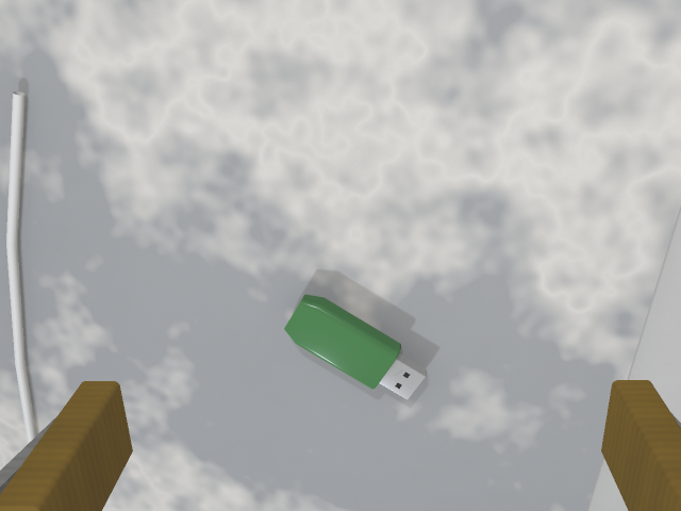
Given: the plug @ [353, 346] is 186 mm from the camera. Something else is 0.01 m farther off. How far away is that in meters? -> 0.196
